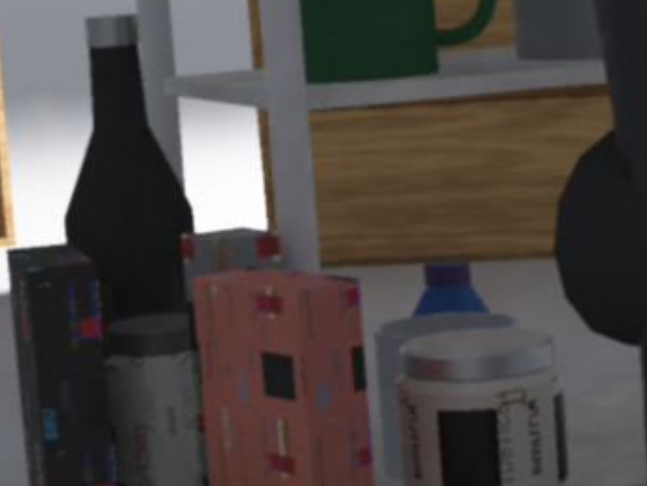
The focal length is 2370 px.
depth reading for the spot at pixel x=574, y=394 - 1.6 m
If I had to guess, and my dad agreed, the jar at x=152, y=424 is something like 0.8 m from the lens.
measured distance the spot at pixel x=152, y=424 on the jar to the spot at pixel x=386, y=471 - 0.2 m
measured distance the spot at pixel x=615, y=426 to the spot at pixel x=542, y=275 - 0.8 m
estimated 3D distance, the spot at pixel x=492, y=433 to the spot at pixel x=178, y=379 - 0.2 m
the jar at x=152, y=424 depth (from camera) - 1.3 m
